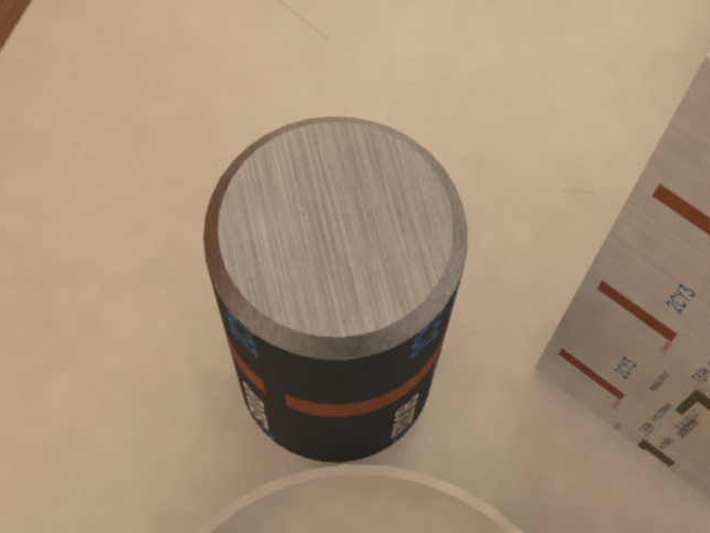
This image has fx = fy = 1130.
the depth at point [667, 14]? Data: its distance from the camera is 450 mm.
450 mm

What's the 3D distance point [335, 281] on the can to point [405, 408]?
80 mm

